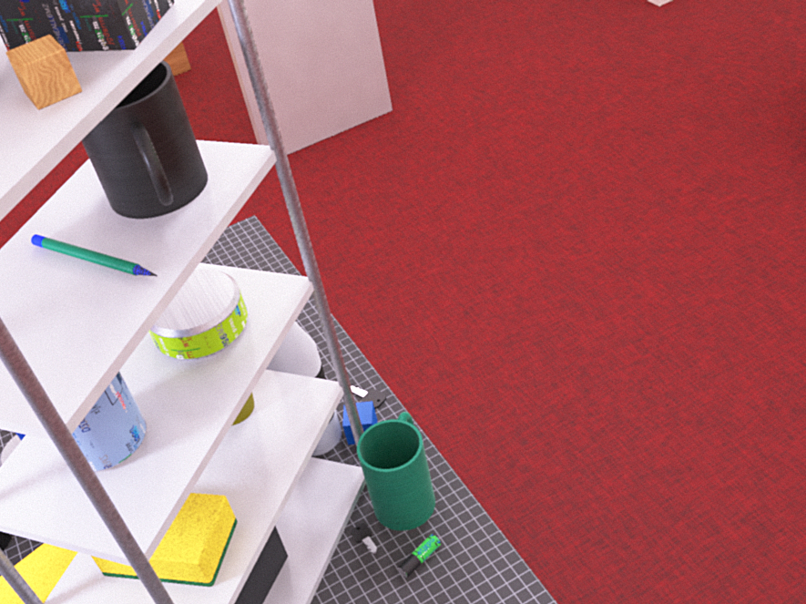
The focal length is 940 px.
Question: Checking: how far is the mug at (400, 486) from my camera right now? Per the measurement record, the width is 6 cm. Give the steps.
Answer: Physical size = 6.0 cm, as given
Edge pixels: (366, 482), (427, 464)
Apparent size = sqrt((427 - 366)^2 + (482 - 464)^2) = 64 px
Distance from the camera = focal length * physical size / apparent size = 940 * 6.0 / 64 = 88.1 cm
